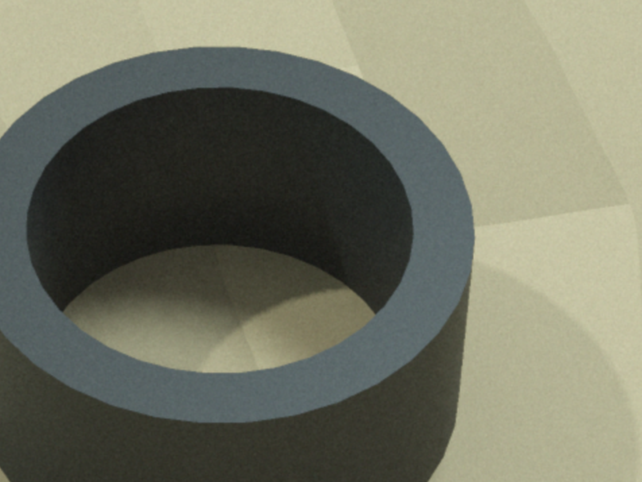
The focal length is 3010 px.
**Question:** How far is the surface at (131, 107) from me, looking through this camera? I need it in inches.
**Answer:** 24.1 inches

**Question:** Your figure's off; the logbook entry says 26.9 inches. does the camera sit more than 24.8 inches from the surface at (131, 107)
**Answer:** yes

